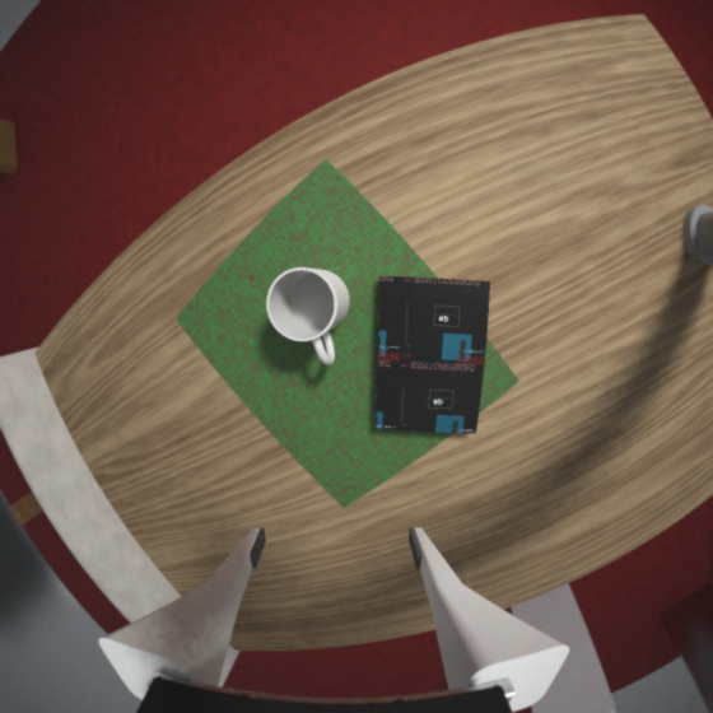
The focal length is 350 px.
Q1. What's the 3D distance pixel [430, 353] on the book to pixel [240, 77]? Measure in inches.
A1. Roughly 64.1 in

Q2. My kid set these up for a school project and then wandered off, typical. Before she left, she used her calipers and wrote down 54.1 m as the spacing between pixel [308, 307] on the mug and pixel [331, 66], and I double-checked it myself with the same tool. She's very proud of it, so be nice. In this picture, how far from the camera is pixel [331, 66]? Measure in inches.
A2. Roughly 45.4 in

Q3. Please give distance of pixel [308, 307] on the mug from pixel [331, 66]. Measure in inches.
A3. It looks closer to 54.1 in, so I'd double-check that 54.1 m.

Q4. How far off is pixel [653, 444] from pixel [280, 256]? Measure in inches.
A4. Roughly 24.7 in

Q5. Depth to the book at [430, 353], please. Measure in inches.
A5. Roughly 16.3 in

